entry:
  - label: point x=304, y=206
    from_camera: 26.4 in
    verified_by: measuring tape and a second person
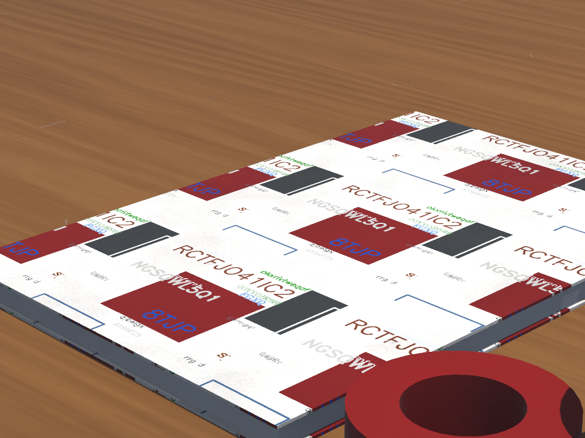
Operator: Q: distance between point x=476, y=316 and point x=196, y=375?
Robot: approximately 4.3 in
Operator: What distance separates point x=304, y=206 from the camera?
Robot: 26.4 in
